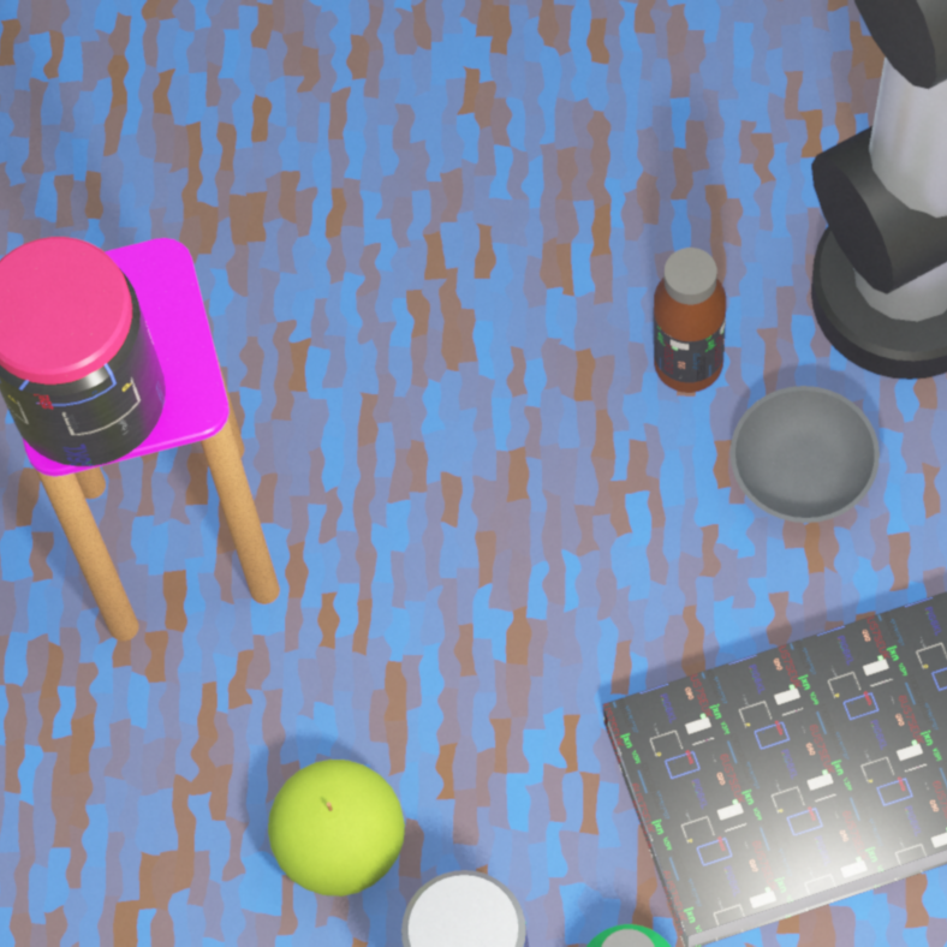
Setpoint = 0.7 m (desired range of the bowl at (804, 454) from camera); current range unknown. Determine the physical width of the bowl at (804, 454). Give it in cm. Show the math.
Depth ≈ 192.7 cm
Edge pixels: (731, 454), (879, 454)
Span in the image = 879 − 731 = 148 px
Focal length ≈ 3250 px
Physical span = depth × span in the image ÷ focal length = 192.7 × 148 ÷ 3250 = 8.8 cm
